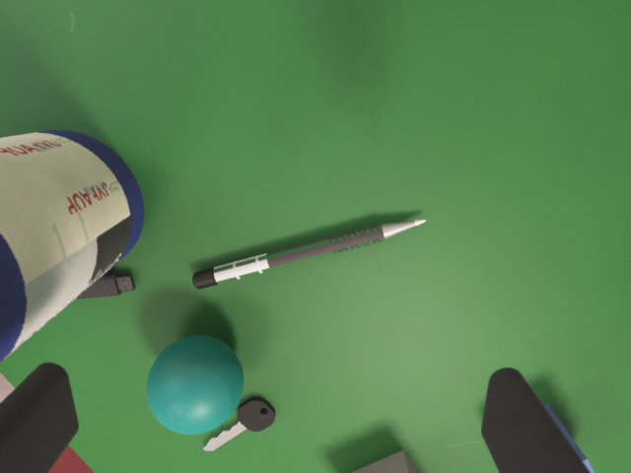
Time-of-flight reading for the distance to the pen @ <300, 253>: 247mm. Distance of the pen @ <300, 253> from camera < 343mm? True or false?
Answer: true
